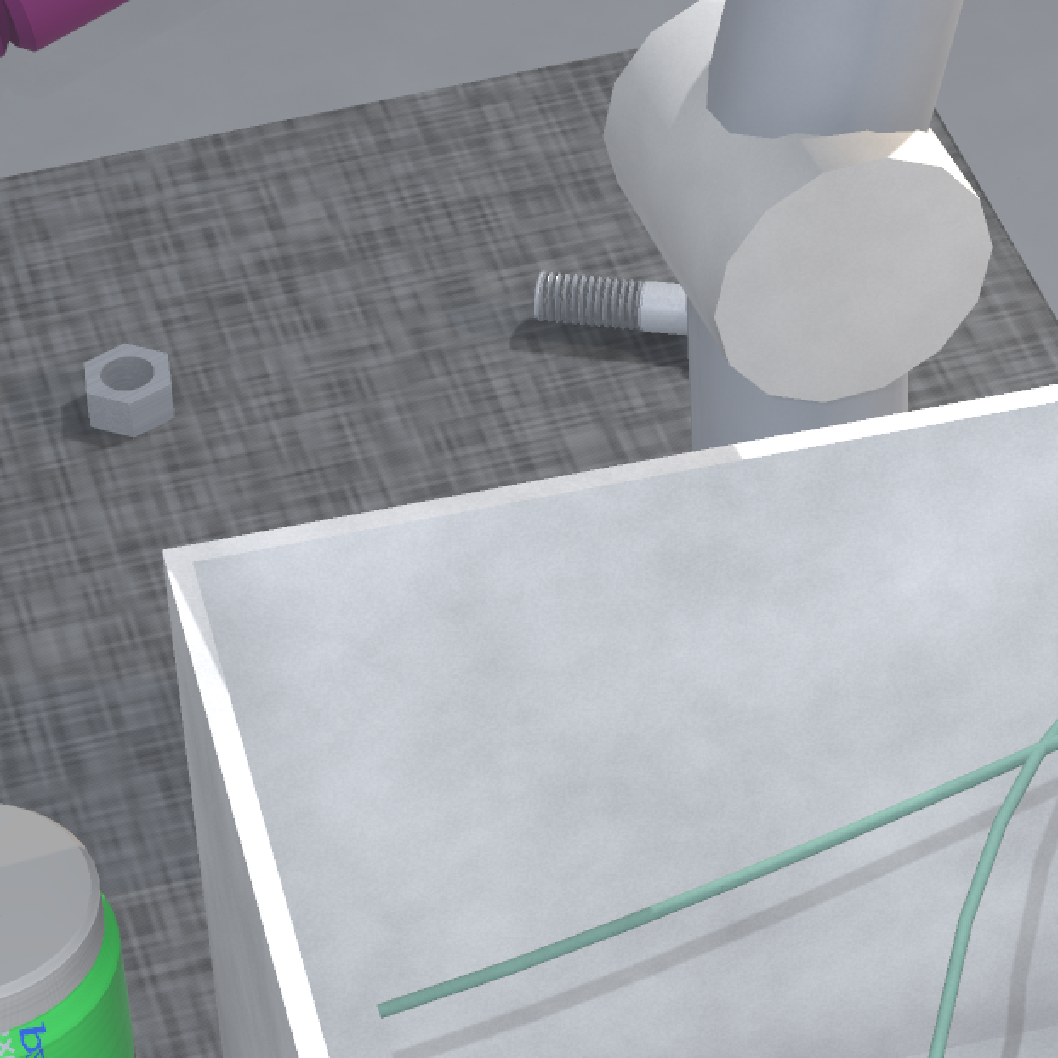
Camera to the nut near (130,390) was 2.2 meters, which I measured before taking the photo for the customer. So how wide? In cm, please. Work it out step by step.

Distance from the camera ~ 220.0 cm (given)
Edges: (86, 394), (171, 386)
Apparent span = sqrt((171 - 86)**2 + (394 - 386)**2) = 85 px
Focal length ~ 5410 px
Physical span = distance from the camera * apparent span / focal length = 220.0 * 85 / 5410 = 3.5 cm
